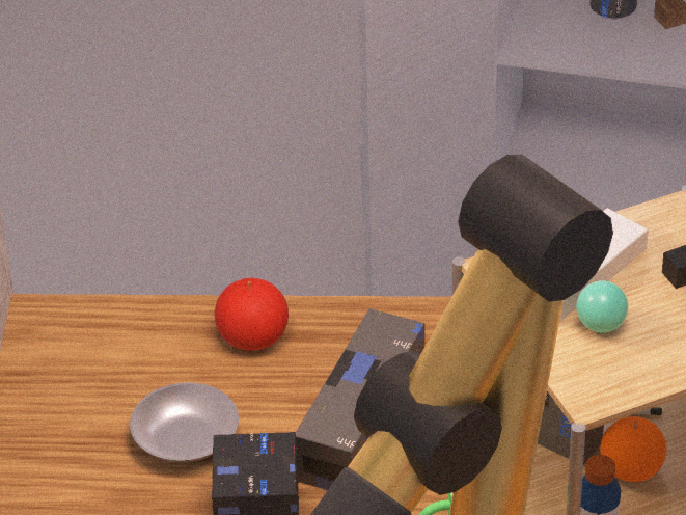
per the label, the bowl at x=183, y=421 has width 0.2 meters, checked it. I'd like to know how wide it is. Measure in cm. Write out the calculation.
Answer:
True size ≈ 20.0 cm (from the question)
So the width is 20.0 cm.
